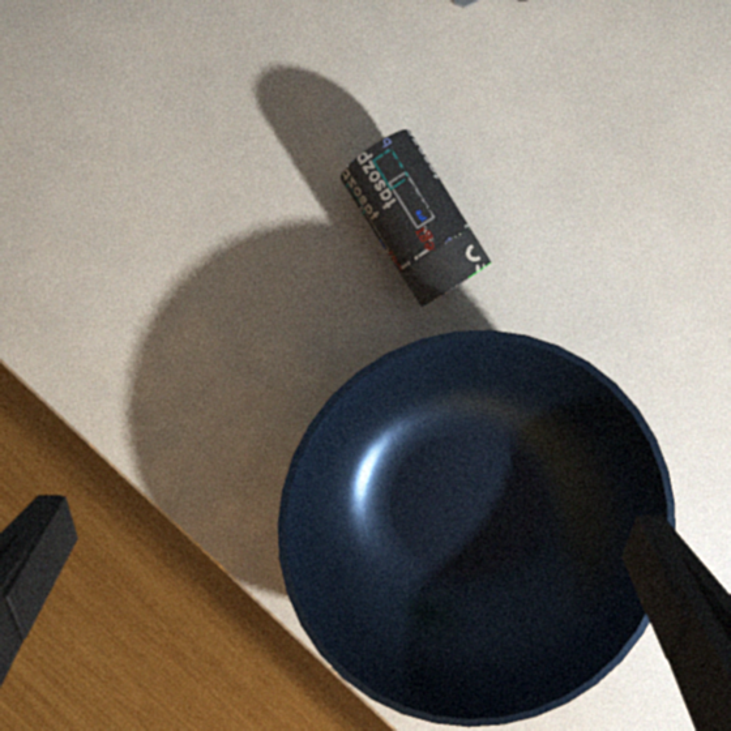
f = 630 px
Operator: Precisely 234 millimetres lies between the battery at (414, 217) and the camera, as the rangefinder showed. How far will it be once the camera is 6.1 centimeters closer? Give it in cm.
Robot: 17.3 centimeters
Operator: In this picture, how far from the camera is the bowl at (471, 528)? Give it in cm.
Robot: 26.9 centimeters
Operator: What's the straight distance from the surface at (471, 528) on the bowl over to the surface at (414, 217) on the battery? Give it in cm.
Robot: 13.2 centimeters
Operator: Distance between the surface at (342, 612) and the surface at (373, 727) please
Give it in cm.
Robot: 43.3 centimeters
